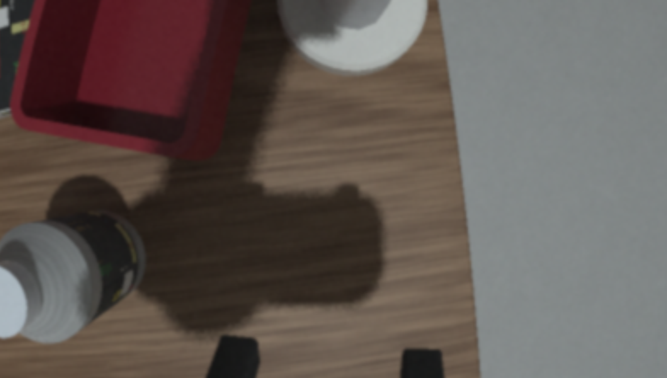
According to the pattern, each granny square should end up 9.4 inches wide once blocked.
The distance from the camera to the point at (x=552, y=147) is 50.6 inches.
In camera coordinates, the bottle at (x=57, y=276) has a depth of 8.1 inches.
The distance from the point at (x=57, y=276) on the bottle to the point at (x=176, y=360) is 5.1 inches.
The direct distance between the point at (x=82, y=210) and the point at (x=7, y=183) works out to 2.4 inches.
